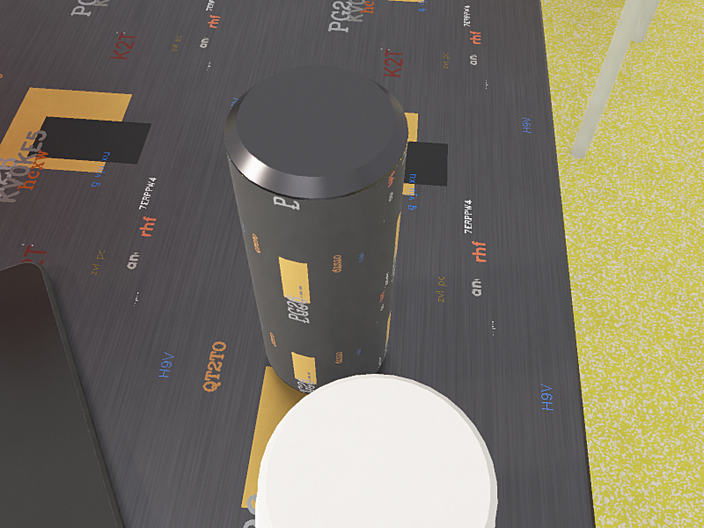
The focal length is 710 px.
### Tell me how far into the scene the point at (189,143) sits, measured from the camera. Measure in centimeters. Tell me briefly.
Depth: 38 cm.

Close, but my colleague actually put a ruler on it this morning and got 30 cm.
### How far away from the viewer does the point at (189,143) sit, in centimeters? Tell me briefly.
I'll go with the given 30 cm.

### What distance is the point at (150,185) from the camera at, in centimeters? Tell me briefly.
Depth: 28.6 cm.

